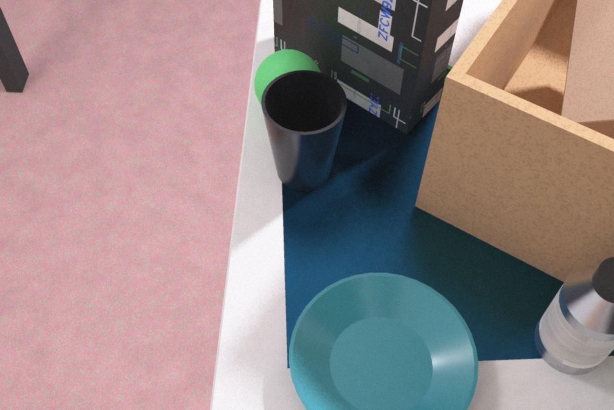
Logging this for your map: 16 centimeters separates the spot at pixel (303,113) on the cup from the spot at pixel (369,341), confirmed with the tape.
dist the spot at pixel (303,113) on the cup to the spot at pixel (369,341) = 16 centimeters
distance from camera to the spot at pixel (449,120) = 41.8 centimeters
